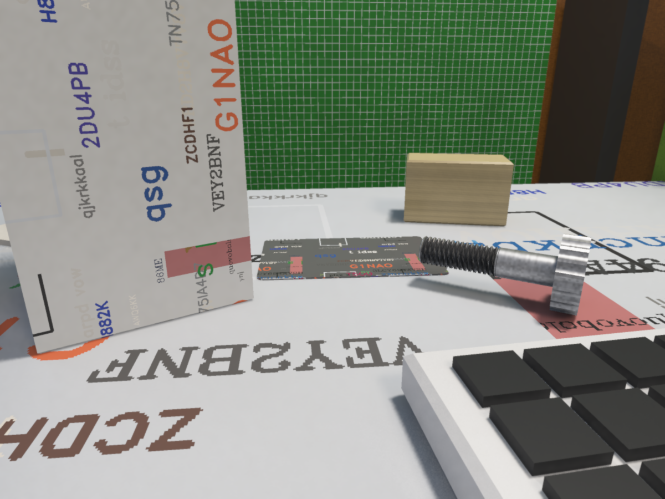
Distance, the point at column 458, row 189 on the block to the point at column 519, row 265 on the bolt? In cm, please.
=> 10.9
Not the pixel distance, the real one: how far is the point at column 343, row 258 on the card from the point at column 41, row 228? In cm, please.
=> 12.7
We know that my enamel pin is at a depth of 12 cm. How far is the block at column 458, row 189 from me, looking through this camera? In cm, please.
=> 27.4
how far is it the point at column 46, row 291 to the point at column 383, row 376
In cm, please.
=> 10.6
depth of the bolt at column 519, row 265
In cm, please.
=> 17.4
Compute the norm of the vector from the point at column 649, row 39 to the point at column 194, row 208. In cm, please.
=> 304.3
